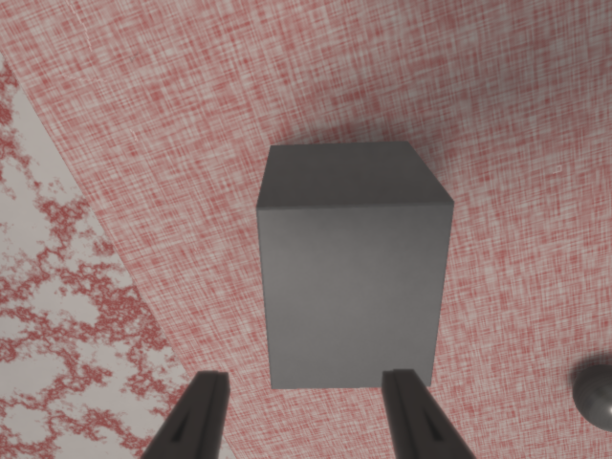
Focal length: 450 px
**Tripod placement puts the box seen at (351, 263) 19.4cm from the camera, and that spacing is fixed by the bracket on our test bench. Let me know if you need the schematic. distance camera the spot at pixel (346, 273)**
19.6cm

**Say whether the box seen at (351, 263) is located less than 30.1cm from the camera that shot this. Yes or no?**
Yes

